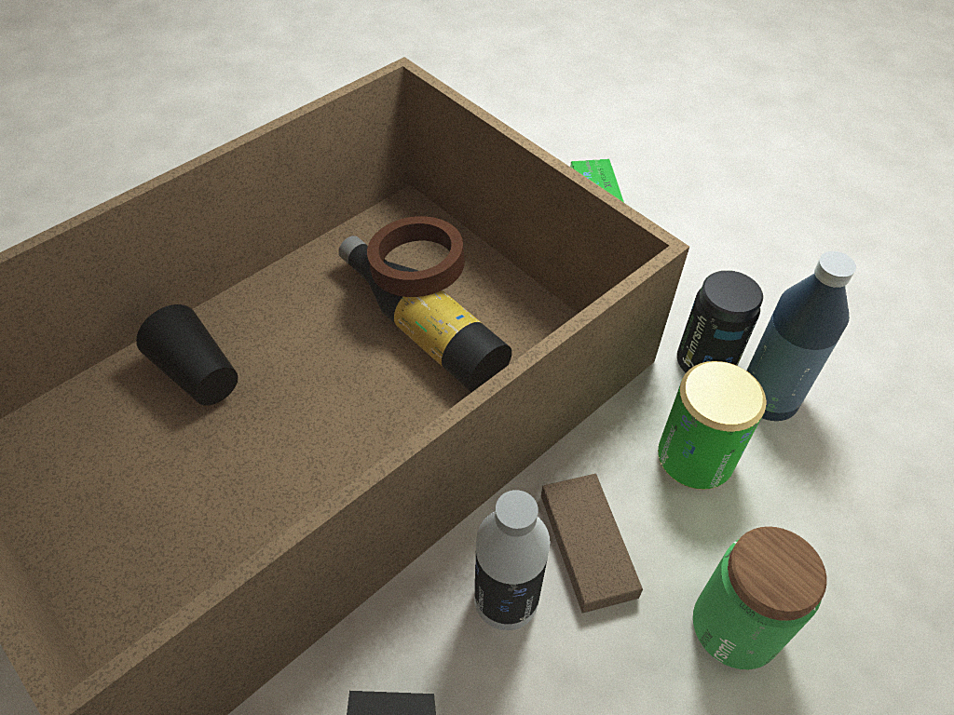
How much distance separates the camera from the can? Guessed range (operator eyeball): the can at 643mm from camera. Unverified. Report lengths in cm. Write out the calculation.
Actual size ≈ 7.0 cm
Edges: (672, 406), (746, 443)
Apparent size = √((746 − 672)² + (443 − 406)²) = 83 px
Focal length ≈ 820 px
Depth = focal length × actual size ÷ apparent size = 820 × 7.0 ÷ 83 = 69.2 cm
